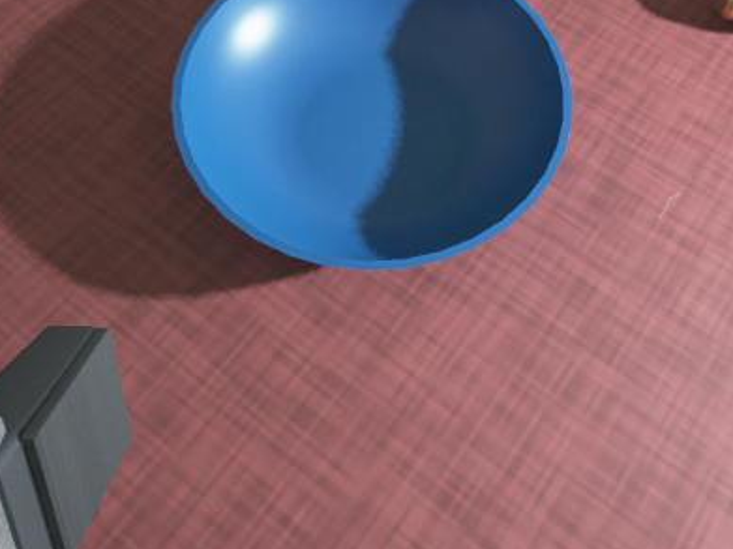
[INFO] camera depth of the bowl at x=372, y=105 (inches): 10.3
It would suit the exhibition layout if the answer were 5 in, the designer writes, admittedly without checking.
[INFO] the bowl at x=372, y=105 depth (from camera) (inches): 10.3
